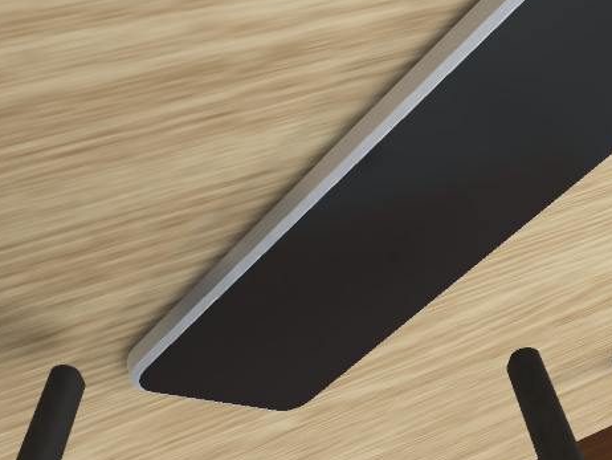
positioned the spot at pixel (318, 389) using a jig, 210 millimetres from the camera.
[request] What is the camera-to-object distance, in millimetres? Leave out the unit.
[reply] 210
